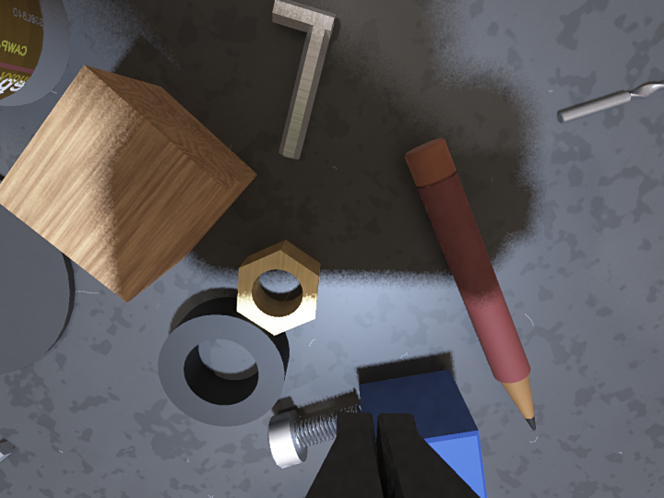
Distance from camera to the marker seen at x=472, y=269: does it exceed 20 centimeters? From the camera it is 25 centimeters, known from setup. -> yes
